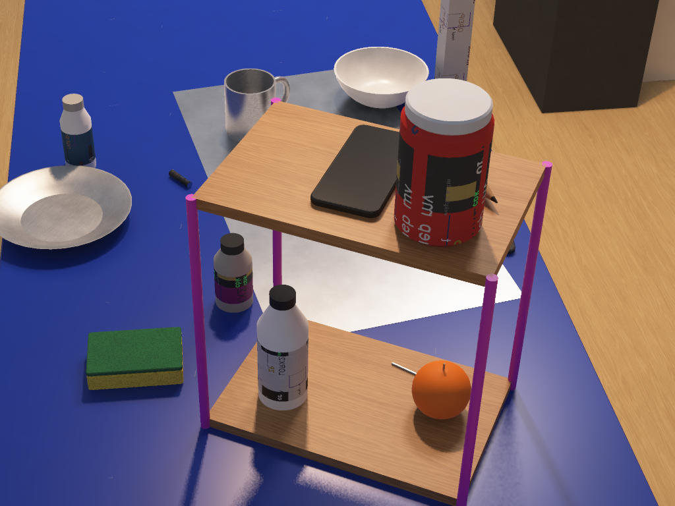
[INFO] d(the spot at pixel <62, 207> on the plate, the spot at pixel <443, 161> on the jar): 81.7 centimeters
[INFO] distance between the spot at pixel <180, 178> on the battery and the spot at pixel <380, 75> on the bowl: 43.8 centimeters
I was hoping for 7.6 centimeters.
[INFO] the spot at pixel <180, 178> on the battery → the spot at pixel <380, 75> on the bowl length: 43.8 centimeters
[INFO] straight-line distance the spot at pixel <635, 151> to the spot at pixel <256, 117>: 177.3 centimeters
